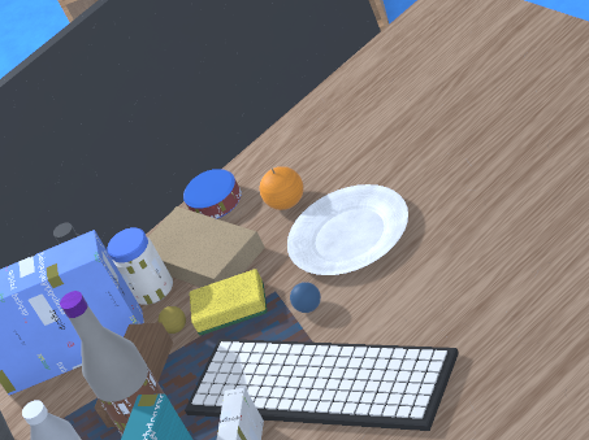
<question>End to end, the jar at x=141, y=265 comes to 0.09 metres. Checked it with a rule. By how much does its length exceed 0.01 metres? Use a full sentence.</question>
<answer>Going by the figure you gave, it's 0.08 metres.</answer>
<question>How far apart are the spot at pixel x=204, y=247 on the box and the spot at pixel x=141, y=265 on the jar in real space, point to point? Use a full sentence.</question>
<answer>Taking depth into account, the spot at pixel x=204, y=247 on the box and the spot at pixel x=141, y=265 on the jar are 0.08 metres apart.</answer>
